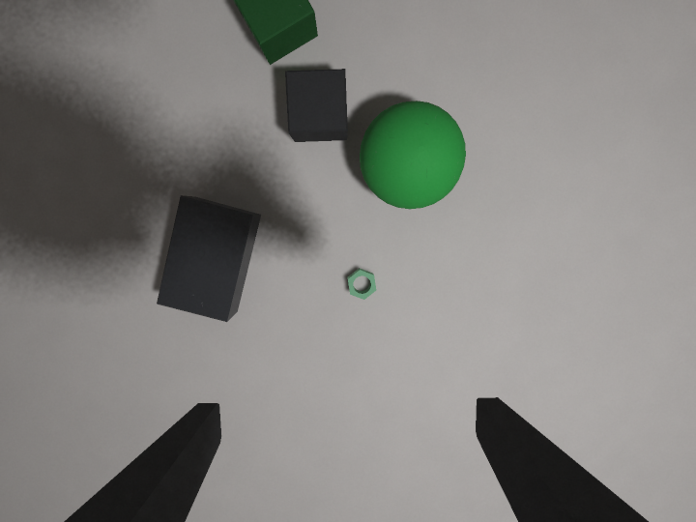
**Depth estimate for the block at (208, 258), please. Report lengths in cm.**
~27.4 centimeters.

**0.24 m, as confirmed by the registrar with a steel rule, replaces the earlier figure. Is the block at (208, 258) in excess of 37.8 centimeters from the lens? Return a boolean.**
False

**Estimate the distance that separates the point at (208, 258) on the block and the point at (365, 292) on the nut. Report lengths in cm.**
~9.8 centimeters.

